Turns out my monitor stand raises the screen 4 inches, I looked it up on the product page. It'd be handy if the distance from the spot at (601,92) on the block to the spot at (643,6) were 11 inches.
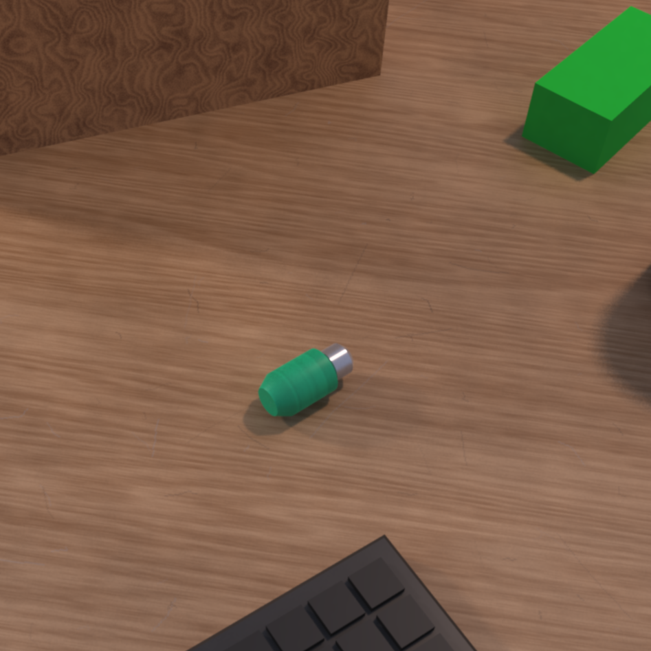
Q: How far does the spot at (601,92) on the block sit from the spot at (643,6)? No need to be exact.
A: 7 inches
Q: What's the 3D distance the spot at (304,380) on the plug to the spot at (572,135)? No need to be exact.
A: 10 inches
